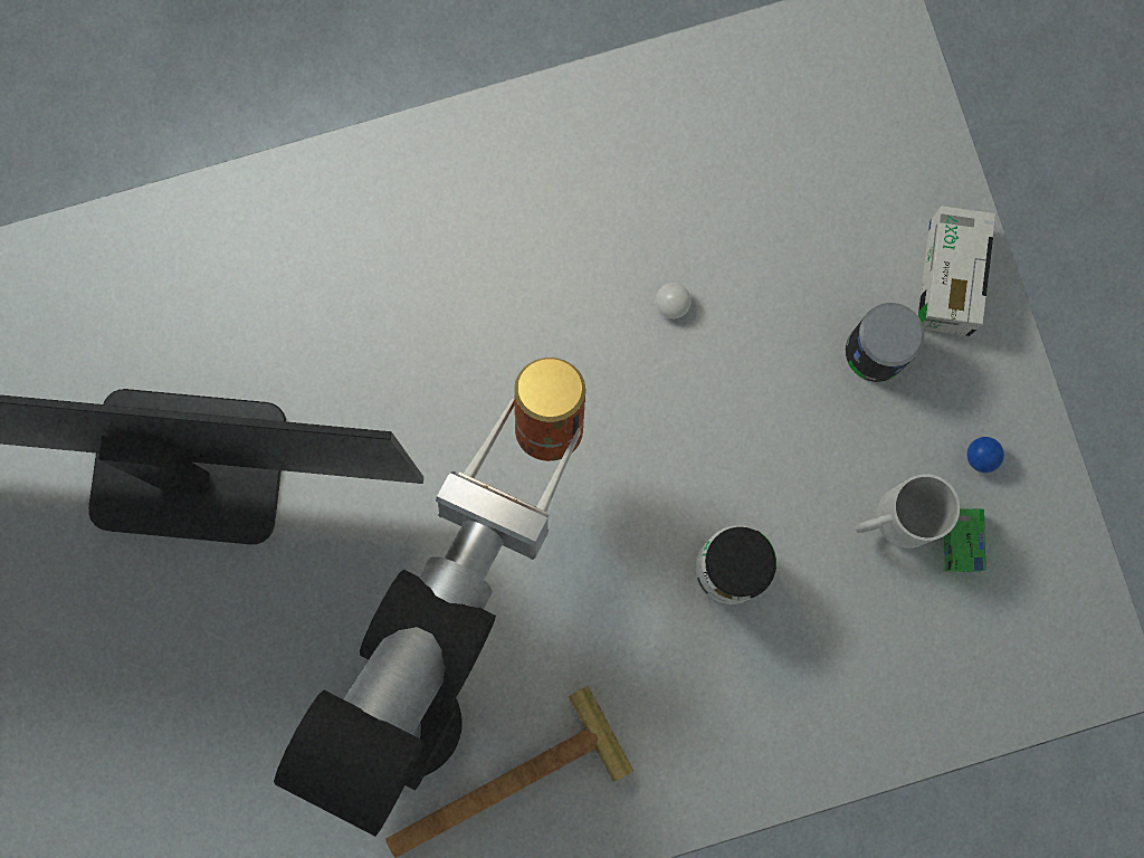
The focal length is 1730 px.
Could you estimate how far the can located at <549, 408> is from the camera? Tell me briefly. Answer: Estimated at 1.77 meters.
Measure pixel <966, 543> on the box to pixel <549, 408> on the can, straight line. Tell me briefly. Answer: approx 0.56 meters
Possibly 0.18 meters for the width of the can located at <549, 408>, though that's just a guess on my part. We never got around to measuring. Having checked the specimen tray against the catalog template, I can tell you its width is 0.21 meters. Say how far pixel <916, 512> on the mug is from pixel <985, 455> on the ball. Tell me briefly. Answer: Approximately 0.1 meters.
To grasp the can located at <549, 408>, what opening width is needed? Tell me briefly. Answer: 0.07 meters or so.
